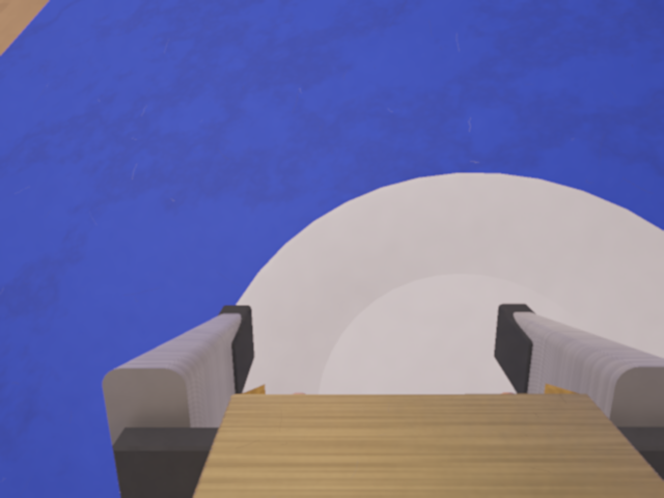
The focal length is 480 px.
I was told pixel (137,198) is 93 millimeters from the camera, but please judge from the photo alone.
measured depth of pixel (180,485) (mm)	82
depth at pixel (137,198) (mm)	293
